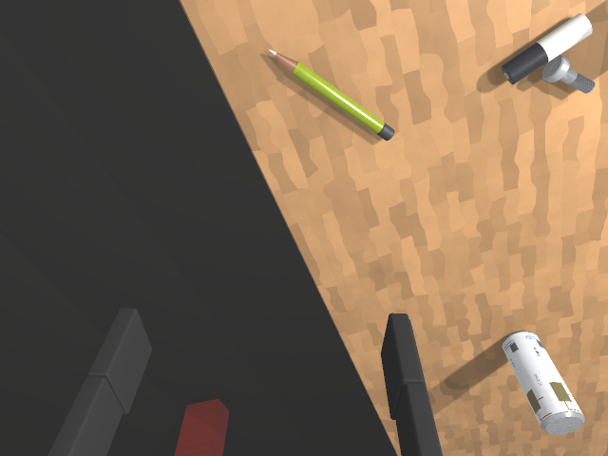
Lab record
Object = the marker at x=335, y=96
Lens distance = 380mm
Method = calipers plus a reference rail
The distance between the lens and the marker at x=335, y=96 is 380mm.
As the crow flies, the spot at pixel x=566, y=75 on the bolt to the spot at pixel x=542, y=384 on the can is 394mm.
